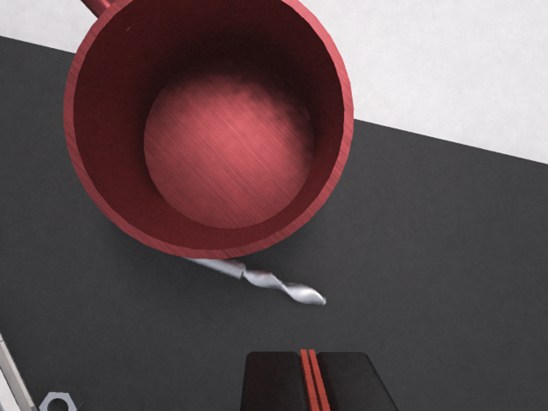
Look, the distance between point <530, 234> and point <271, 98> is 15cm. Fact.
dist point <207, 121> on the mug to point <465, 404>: 20cm.
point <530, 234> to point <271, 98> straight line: 15cm.
